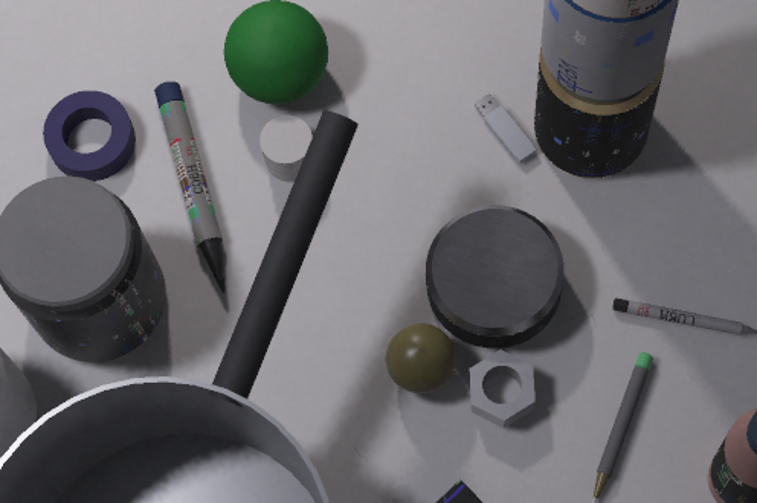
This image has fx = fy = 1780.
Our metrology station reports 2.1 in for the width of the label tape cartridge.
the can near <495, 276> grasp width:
3.3 in
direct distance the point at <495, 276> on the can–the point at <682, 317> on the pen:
4.8 in
